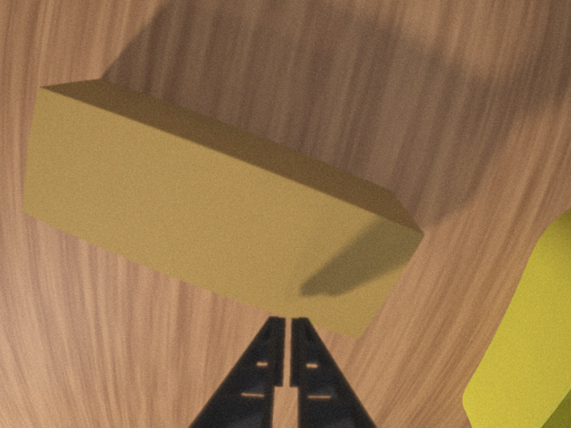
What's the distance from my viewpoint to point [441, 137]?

13.4 centimetres

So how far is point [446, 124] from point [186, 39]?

10.5 centimetres

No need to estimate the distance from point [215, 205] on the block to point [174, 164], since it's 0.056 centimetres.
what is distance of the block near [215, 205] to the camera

10.2 centimetres

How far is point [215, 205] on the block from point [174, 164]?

I think there's been a mix-up: it looks like 1.6 centimetres, not 0.056 centimetres.

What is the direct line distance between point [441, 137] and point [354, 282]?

6.9 centimetres

